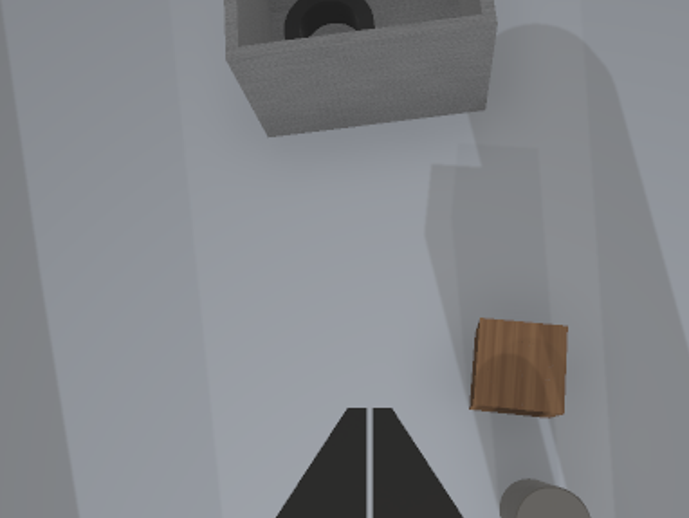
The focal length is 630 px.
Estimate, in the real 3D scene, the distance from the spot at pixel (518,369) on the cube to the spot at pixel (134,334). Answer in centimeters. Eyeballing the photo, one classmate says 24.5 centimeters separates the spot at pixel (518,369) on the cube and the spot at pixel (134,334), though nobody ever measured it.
approx 19.7 centimeters

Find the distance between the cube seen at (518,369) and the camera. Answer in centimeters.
Depth: 26.3 centimeters.

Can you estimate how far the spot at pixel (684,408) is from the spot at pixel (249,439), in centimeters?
approx 20.9 centimeters

